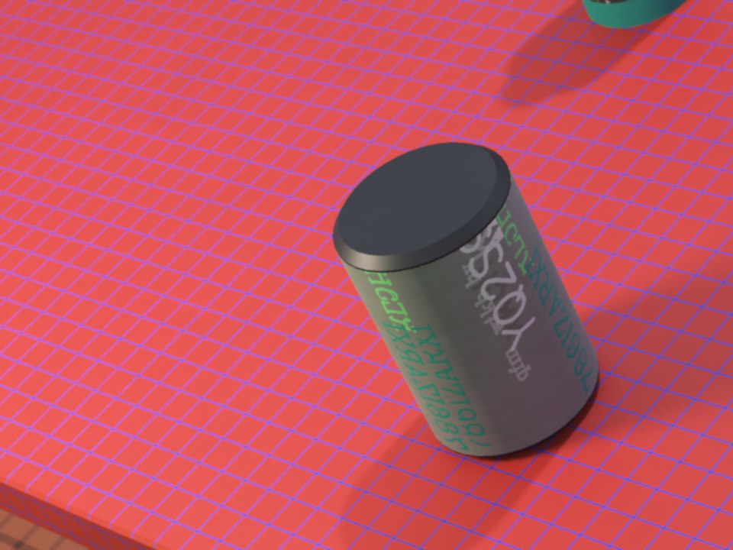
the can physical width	73 mm
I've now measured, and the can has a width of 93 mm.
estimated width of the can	93 mm
